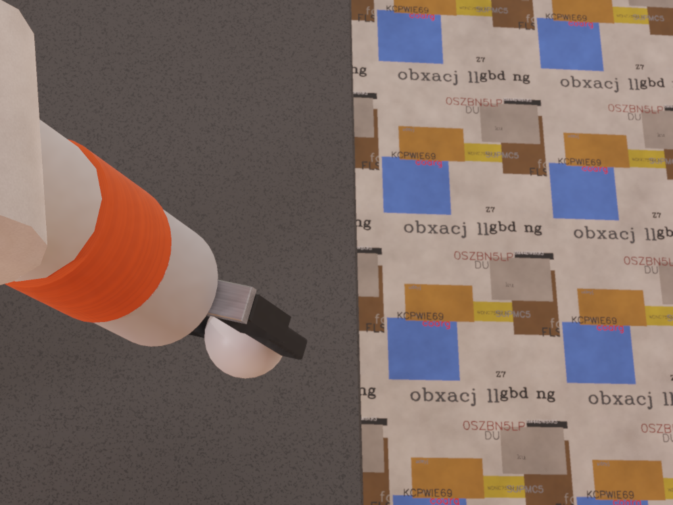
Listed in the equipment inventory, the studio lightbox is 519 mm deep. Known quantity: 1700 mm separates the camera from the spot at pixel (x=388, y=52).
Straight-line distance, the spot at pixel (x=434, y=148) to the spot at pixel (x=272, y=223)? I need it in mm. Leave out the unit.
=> 796
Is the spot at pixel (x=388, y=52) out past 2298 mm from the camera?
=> nope
